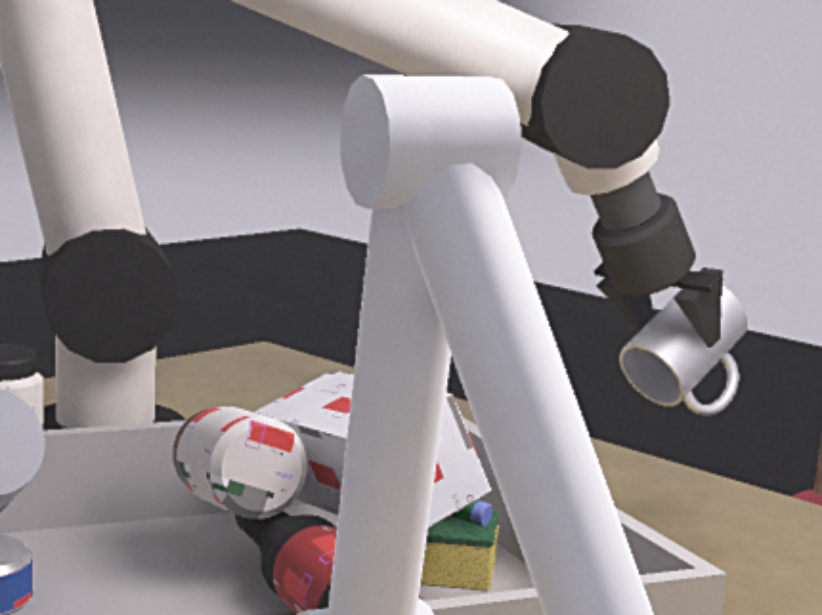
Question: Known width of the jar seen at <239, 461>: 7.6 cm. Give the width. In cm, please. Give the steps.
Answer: Actual span = 7.6 cm (given)
Answer: 7.6 cm
